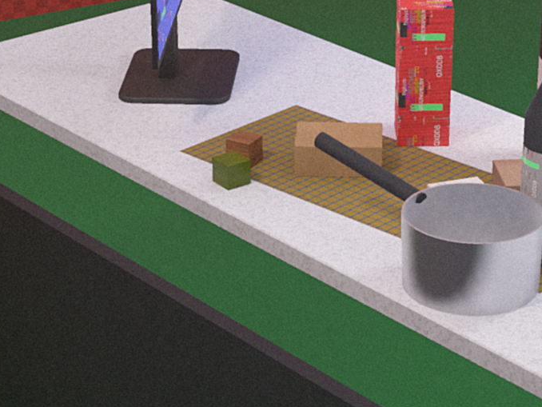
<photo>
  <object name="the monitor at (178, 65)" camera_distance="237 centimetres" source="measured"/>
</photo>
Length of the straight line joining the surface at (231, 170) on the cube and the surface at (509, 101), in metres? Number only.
1.9
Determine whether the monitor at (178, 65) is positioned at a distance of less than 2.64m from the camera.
yes
